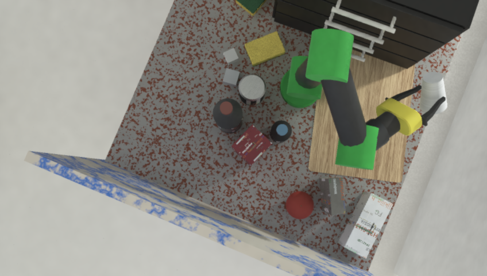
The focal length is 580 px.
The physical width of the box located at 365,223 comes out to 0.3 ft.
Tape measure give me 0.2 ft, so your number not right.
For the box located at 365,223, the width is 0.2 ft.
